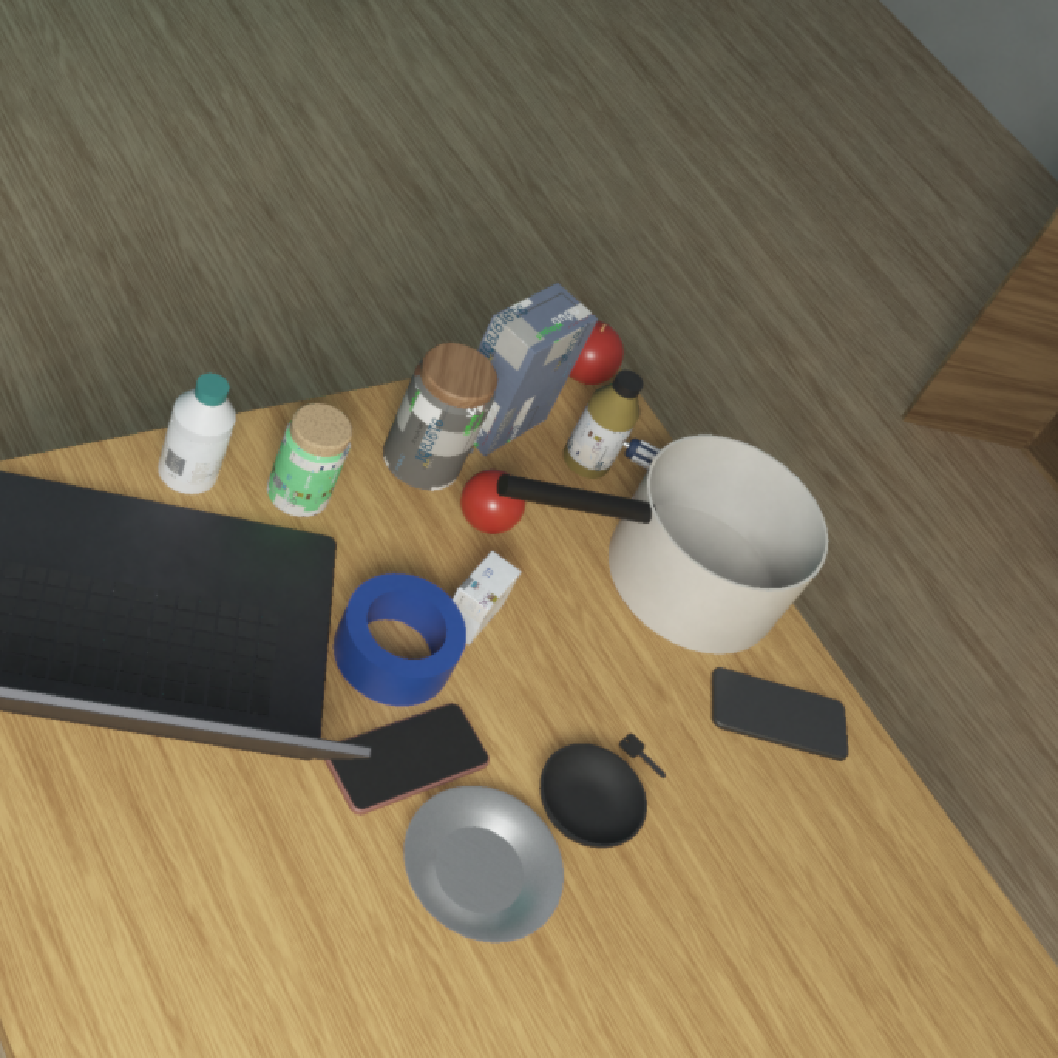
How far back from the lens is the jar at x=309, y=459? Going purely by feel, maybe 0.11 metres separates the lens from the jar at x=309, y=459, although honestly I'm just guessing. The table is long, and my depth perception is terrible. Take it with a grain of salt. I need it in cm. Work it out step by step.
True size ≈ 6.0 cm
Edges: (280, 449), (339, 471)
Size in the image = sqrt((339 - 280)^2 + (471 - 449)^2) = 63 px
Focal length ≈ 1570 px
Depth = focal length * true size / size in the image = 1570 * 6.0 / 63 = 149.5 cm
